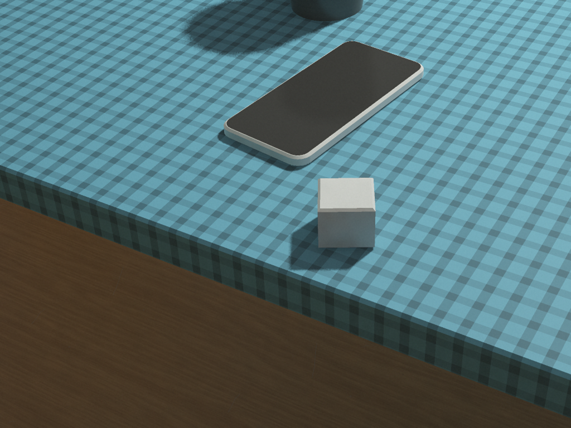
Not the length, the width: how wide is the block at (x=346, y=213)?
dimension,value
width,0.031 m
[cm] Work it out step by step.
Actual span: about 3.1 cm, as given
Answer: 3.1 cm
